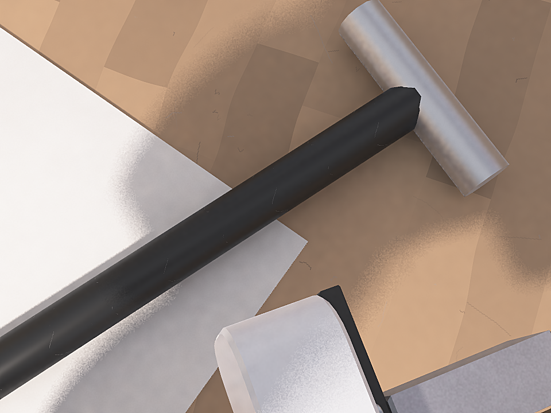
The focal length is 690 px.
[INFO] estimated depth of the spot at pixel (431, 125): 0.346 metres
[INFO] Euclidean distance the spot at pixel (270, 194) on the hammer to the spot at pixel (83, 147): 0.107 metres
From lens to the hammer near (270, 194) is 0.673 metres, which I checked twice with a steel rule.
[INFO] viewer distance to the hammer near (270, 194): 0.673 metres
